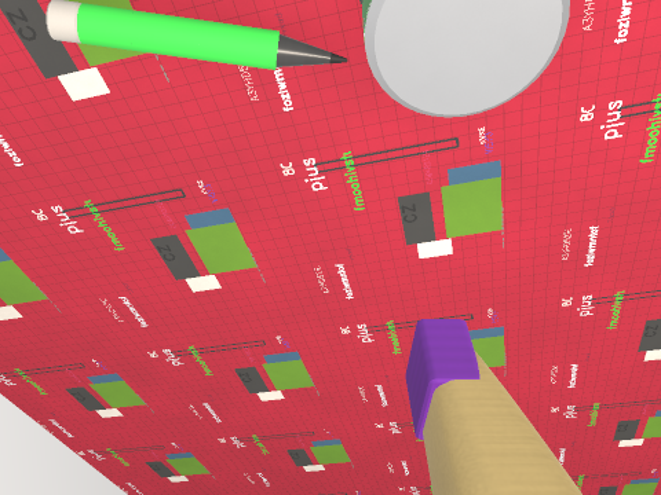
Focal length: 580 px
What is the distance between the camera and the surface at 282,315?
0.444 m.
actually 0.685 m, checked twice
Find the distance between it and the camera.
0.685 m.
